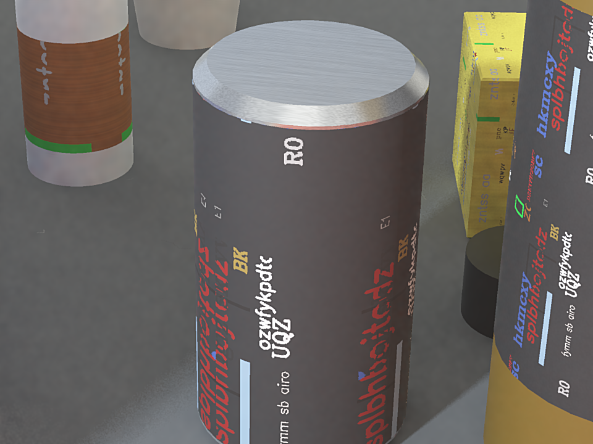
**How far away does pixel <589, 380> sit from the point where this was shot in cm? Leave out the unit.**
41.1

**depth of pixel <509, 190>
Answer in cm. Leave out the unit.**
42.8

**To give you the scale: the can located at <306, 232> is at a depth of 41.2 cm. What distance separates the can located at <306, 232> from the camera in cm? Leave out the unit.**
41.2

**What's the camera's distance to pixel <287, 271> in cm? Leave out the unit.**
41.9

